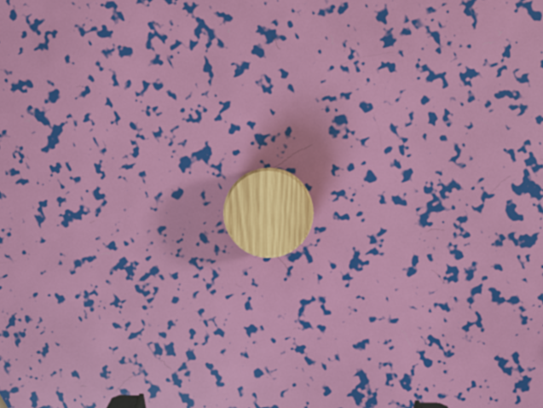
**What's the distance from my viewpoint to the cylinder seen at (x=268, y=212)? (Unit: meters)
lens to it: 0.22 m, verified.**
0.22 m

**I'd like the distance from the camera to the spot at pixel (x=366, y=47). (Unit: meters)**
0.23 m

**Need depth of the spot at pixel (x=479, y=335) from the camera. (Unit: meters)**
0.24 m

